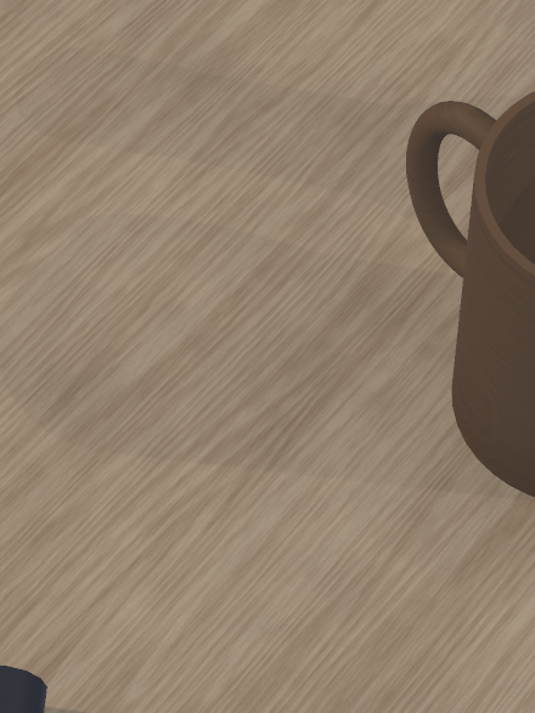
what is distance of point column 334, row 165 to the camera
71.6 centimeters
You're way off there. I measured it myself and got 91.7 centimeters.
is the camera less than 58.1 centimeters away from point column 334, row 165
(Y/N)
N
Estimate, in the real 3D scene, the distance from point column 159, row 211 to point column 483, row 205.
21.9 centimeters
